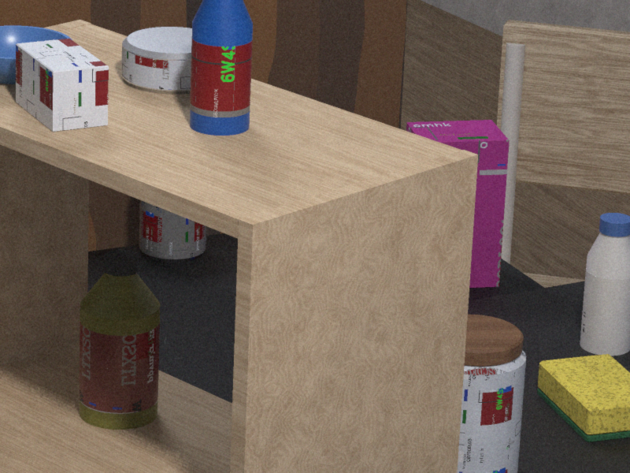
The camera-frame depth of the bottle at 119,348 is 2.3 m.
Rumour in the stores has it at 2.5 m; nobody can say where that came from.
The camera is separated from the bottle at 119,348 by 2.3 m.
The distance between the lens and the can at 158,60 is 2.22 m.
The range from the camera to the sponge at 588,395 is 2.39 m.
